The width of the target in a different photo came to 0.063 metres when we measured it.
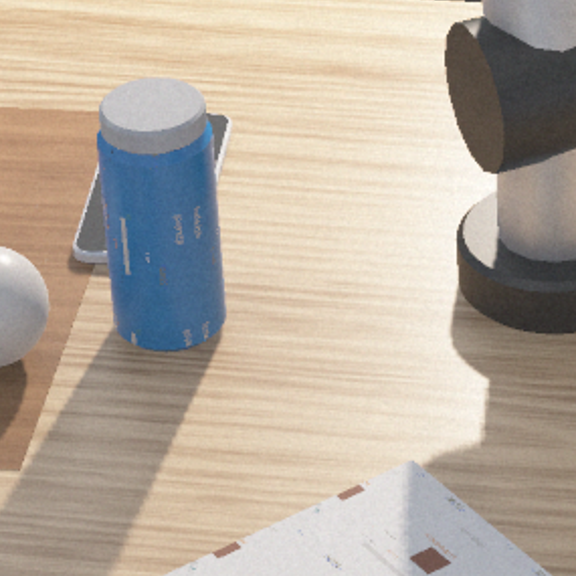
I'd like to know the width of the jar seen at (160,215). 0.06 metres
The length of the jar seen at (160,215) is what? 0.15 metres
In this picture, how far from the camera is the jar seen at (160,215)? 2.29 metres
